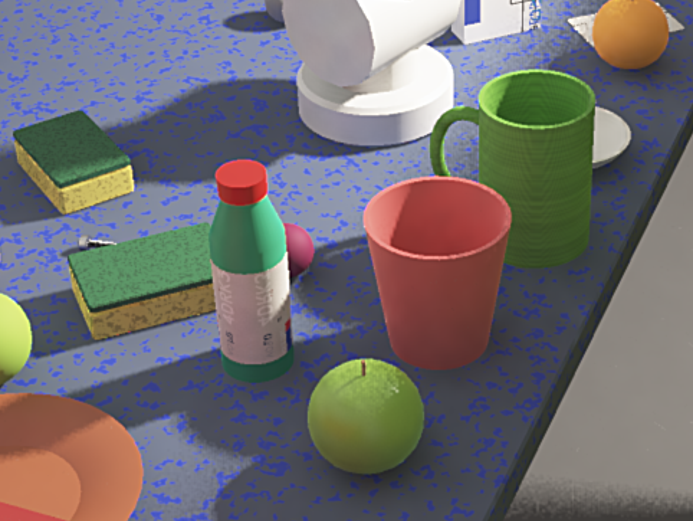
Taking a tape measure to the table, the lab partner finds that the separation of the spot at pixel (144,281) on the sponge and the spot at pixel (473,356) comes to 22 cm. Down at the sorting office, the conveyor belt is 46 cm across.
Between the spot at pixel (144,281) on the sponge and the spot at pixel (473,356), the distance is 22 cm.
